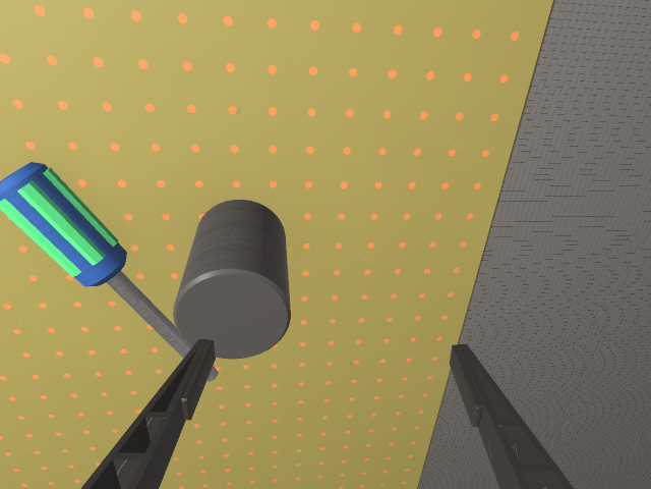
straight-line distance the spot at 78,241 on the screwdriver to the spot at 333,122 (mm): 113
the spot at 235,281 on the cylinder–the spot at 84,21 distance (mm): 106
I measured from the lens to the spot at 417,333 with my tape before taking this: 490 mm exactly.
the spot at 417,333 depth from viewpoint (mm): 490
